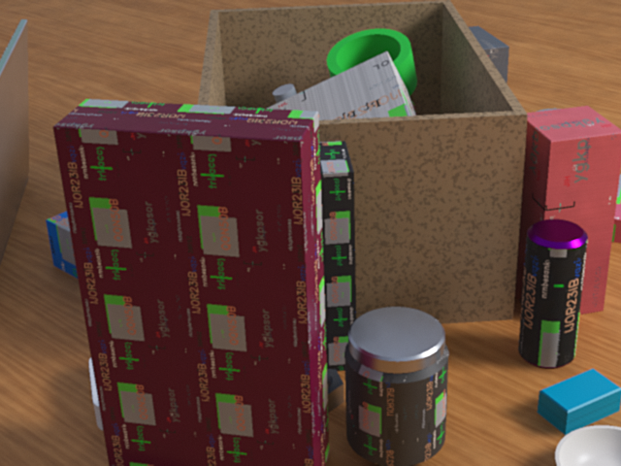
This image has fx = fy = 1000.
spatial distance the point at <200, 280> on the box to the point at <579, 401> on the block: 34.7 cm
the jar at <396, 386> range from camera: 76.5 cm
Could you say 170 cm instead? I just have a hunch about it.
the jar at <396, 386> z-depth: 76.5 cm
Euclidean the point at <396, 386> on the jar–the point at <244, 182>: 21.2 cm
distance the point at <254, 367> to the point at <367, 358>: 9 cm
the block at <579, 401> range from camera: 83.6 cm
